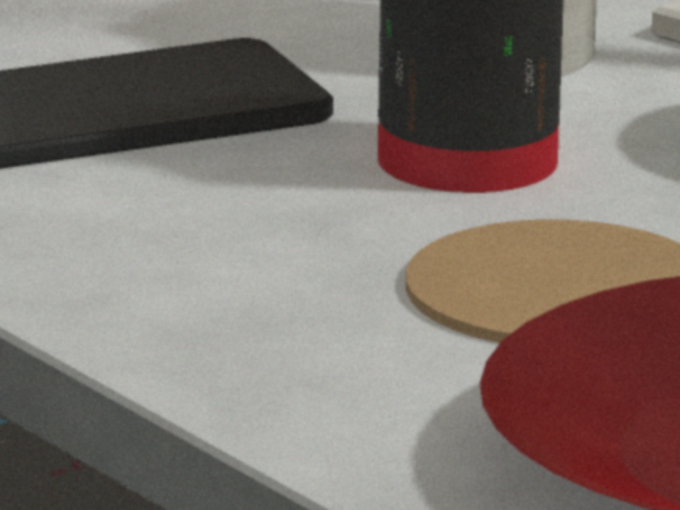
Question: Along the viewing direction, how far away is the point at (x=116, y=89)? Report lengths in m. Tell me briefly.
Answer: Maybe 1.99 m.

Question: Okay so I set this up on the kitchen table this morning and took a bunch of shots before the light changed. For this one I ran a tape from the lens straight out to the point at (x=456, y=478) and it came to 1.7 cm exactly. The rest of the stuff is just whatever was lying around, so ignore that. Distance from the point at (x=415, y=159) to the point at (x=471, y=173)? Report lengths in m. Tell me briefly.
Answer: Looks like 0.02 m.

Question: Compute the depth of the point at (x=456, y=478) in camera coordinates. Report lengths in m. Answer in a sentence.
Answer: It looks closer to 1.71 m, so I'd double-check that 1.7 cm.

